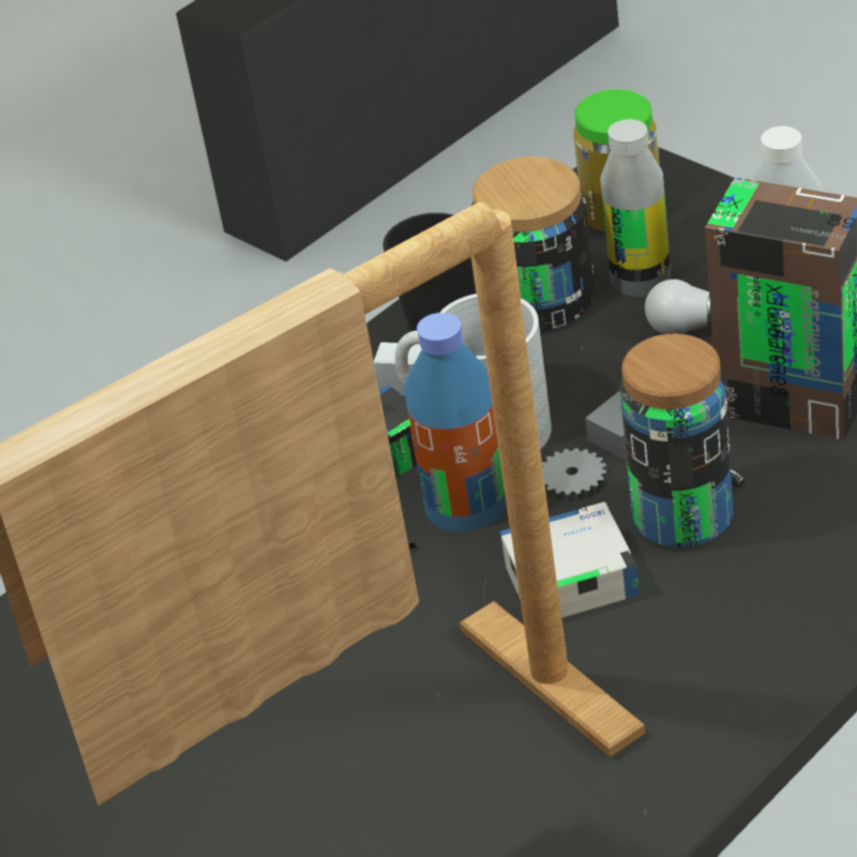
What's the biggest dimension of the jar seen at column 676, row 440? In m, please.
around 0.15 m

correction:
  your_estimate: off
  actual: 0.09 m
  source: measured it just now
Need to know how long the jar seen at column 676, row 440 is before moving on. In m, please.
0.09 m

